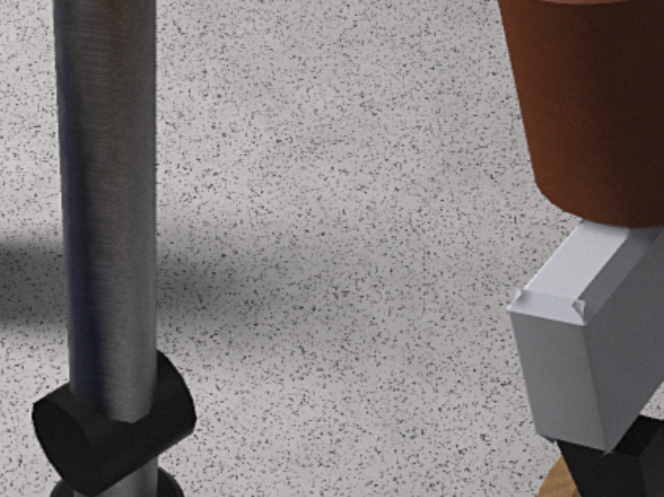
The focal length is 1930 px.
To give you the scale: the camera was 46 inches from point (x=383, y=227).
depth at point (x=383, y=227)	46 inches
